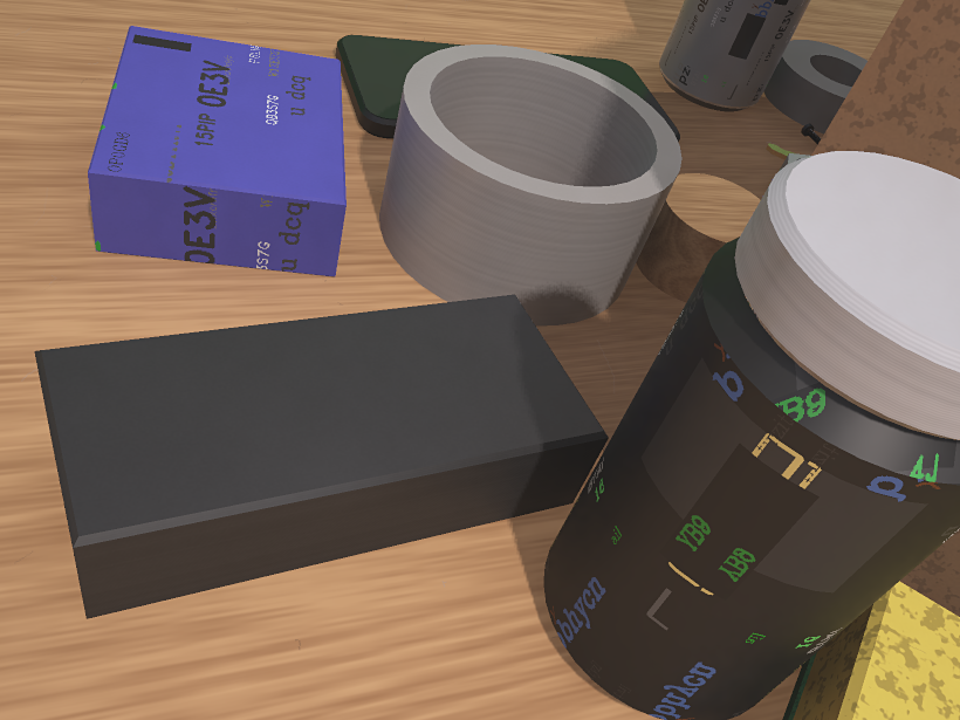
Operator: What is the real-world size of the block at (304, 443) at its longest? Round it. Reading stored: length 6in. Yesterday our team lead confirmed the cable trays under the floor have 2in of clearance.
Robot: 6in.
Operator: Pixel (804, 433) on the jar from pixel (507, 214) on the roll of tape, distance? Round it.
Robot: 7in.
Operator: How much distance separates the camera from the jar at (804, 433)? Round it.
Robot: 6in.
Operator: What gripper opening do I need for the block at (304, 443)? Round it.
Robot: 3in.
